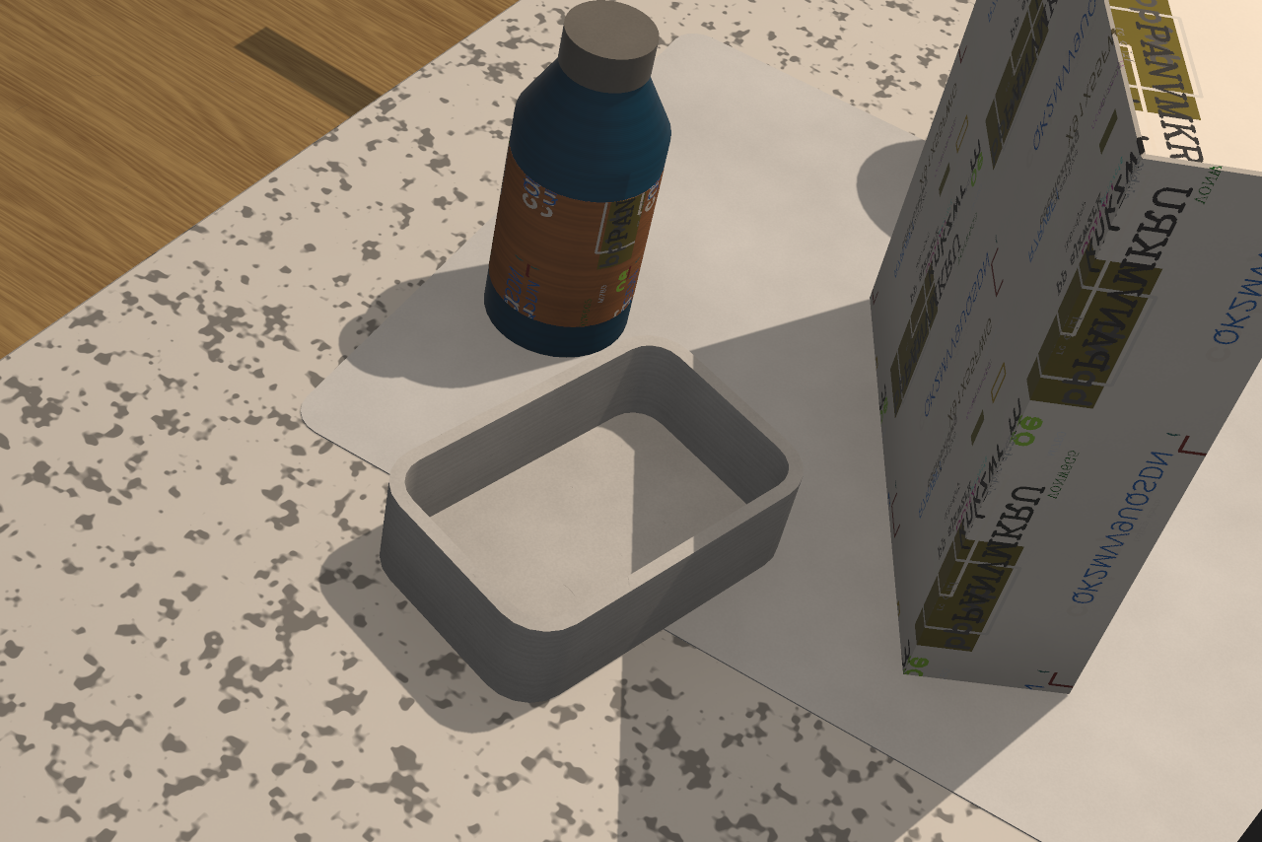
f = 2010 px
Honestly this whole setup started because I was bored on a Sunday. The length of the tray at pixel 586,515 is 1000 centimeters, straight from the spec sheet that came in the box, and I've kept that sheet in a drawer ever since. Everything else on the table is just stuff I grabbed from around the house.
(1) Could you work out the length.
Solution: About 12.4 centimeters, going by the photo. Is 1000 centimeters a typo?
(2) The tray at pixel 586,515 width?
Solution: 8.5 centimeters
